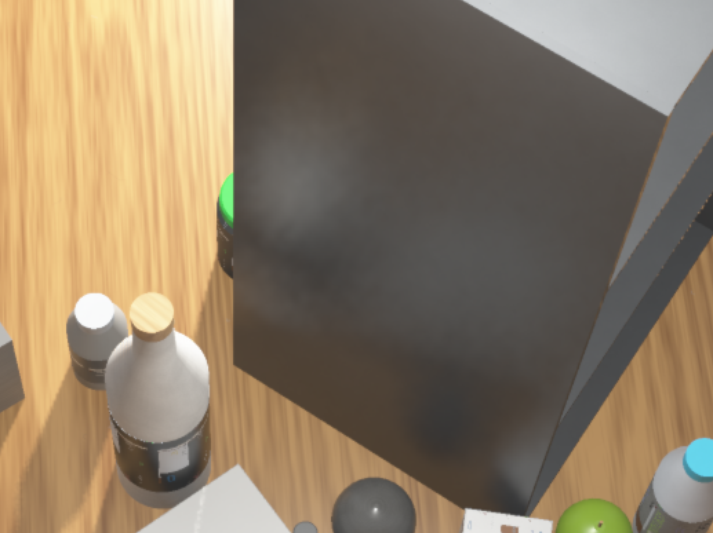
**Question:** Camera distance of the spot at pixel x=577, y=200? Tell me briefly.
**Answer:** Depth: 127.2 cm.

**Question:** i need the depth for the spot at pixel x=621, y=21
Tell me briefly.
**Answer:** The camera is 116.9 cm from the spot at pixel x=621, y=21.

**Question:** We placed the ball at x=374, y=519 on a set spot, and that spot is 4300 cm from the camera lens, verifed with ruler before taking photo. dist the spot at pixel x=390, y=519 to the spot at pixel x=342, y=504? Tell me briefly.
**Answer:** Somewhere around 4 cm.

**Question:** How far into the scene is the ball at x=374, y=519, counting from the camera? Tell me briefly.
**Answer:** It looks closer to 170.9 cm, so I'd double-check that 4300 cm.

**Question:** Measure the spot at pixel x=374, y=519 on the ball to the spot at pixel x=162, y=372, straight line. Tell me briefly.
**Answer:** About 23.7 cm apart.

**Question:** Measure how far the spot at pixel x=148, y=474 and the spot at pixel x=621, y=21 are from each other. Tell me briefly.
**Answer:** The distance is about 67.4 cm.

